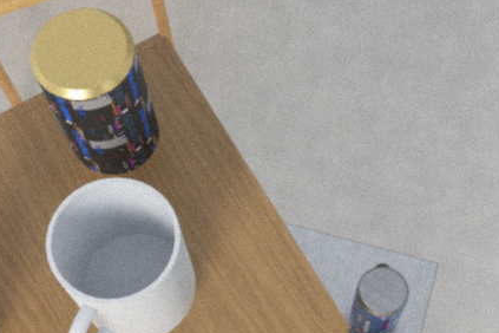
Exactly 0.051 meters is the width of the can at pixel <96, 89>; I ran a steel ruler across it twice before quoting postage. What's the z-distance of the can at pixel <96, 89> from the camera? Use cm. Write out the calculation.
Actual size = 5.1 cm (given)
Endpoints: (54, 113), (141, 69)
Size in the image = sqrt((141 - 54)**2 + (113 - 69)**2) = 97 px
Focal length ~ 900 px
Distance from the camera = focal length * actual size / size in the image = 900 * 5.1 / 97 = 47.3 cm
